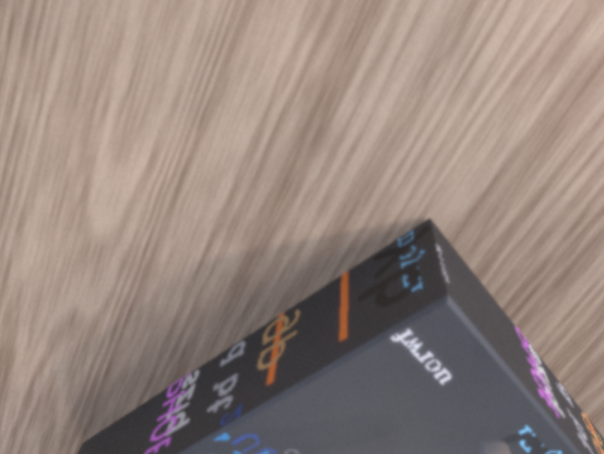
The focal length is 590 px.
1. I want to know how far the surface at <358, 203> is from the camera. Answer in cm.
11.8 centimeters.
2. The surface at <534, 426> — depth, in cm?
10.6 centimeters.
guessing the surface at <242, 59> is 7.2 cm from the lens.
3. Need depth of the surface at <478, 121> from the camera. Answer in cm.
10.8 centimeters.
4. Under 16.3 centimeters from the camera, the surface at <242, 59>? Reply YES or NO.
YES.
